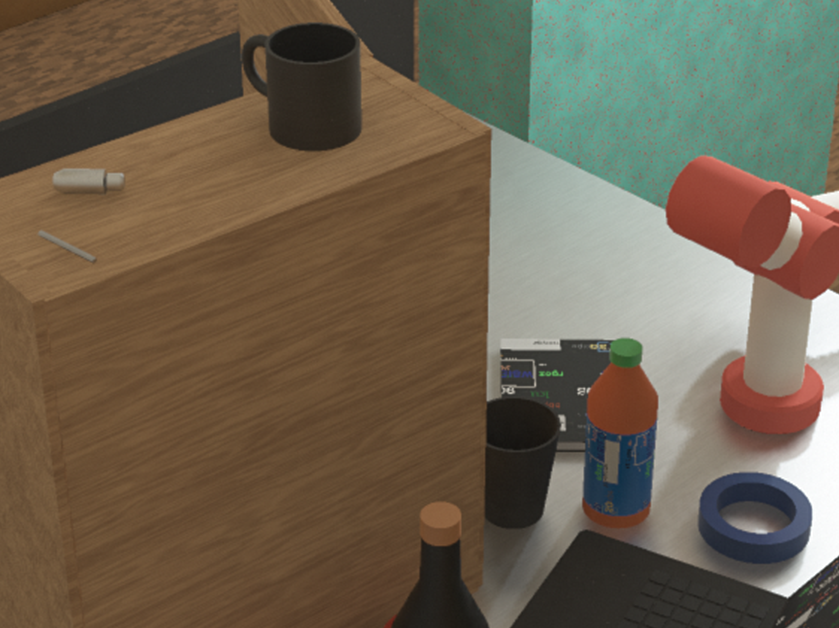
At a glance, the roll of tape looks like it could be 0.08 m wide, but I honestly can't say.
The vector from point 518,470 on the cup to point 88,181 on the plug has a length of 0.56 m.
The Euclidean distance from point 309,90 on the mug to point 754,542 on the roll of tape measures 0.65 m.
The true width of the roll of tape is 0.1 m.
